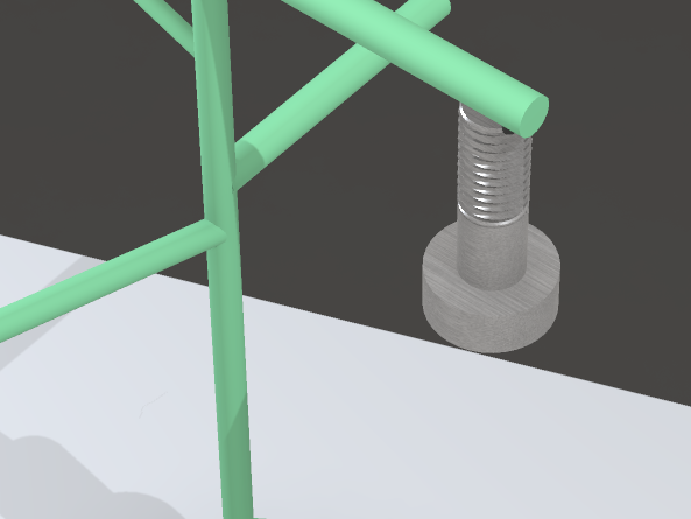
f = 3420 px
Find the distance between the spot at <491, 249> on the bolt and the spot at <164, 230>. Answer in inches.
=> Around 57.1 inches, point to point.
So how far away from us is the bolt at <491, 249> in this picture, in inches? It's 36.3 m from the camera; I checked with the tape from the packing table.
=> That 36.3 m doesn't fit this picture. I'd estimate 36.3 inches.
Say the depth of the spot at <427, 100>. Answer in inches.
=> It's about 96.3 inches away.
